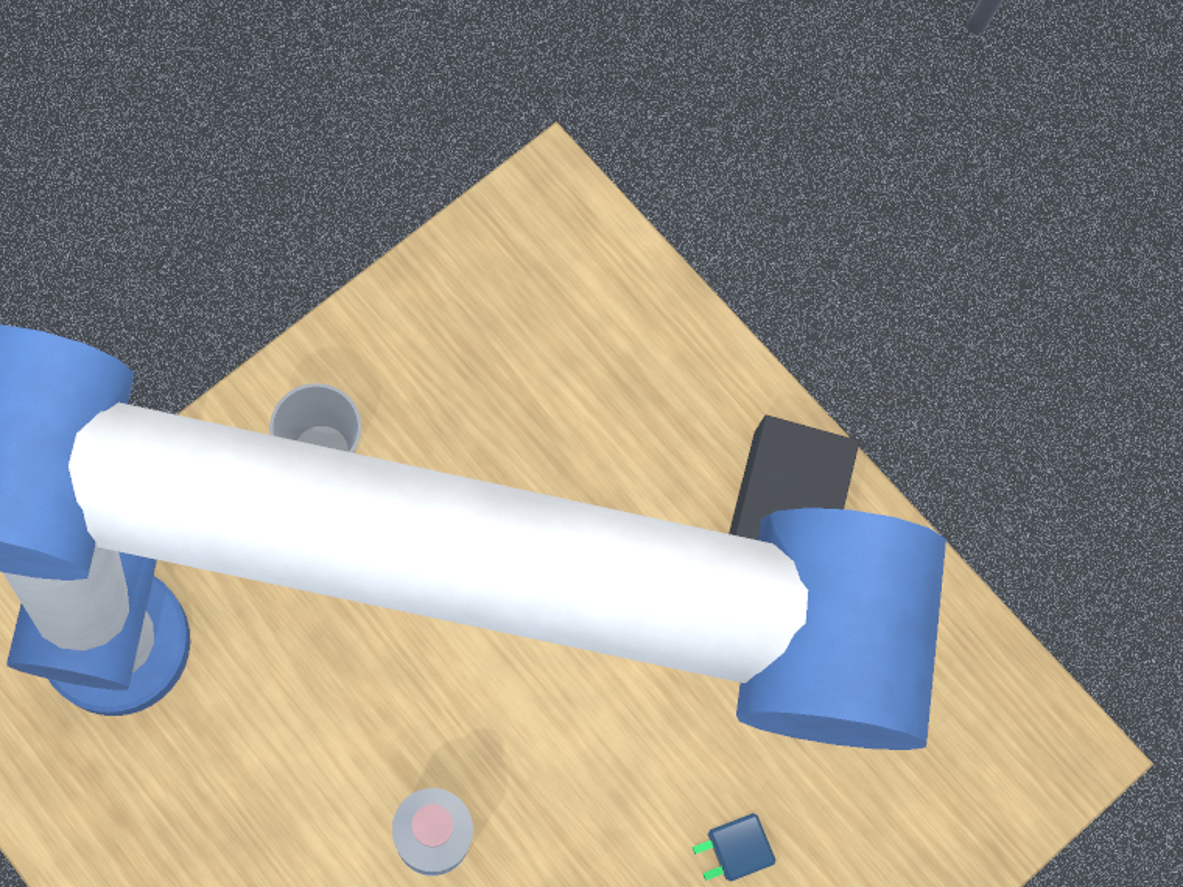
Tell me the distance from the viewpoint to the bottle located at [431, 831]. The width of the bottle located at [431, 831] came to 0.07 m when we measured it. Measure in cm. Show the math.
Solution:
Real span = 7.0 cm, as given
Edge pixels: (397, 849), (469, 813)
Span in the image = √((469 − 397)² + (849 − 813)²) = 80 px
Focal length ≈ 1790 px
Distance from the camera = focal length × real span ÷ span in the image = 1790 × 7.0 ÷ 80 = 156.6 cm
